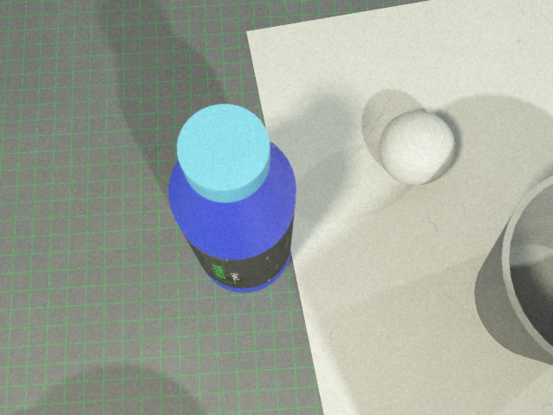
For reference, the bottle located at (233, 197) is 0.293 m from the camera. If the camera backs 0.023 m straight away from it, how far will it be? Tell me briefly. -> That comes to 0.316 m.
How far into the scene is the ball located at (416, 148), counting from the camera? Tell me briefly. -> 0.449 m.
